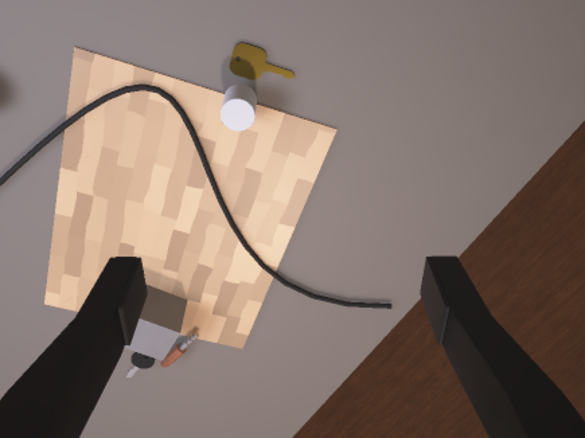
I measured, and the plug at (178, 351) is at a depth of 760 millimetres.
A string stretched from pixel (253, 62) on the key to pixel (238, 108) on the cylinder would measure 54 millimetres.
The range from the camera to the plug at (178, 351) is 760 millimetres.
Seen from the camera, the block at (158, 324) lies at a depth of 665 millimetres.
